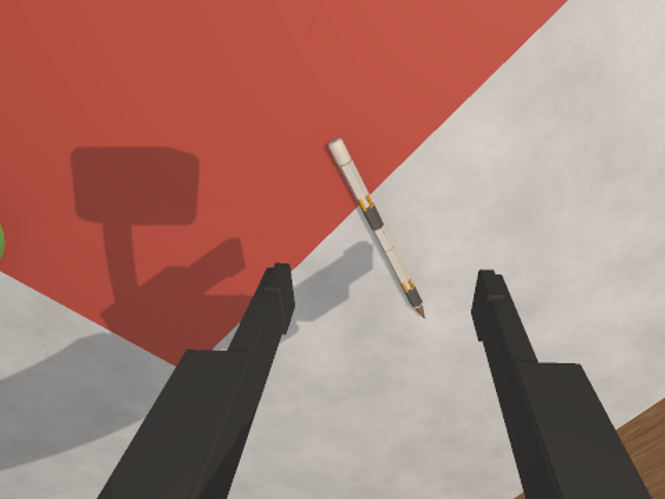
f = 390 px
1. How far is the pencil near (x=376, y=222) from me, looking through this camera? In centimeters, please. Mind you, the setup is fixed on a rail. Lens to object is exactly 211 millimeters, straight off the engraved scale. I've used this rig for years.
21.1 centimetres from the camera.
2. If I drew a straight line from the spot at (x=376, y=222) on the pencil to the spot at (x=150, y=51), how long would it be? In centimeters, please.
I get 13.3 centimetres.
